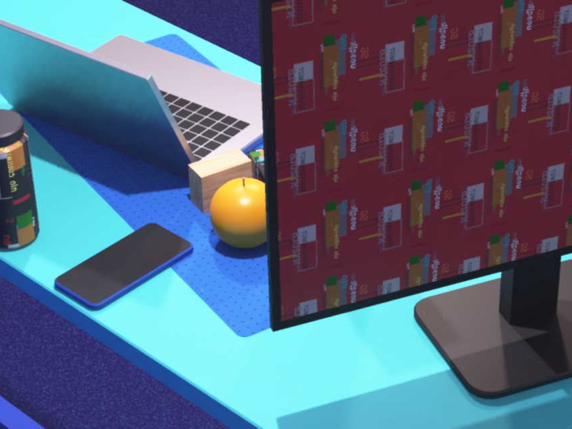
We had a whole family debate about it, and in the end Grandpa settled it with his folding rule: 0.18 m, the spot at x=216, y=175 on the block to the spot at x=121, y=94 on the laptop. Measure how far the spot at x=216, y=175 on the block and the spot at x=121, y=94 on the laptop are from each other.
0.18 m.
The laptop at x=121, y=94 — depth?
2.43 m.
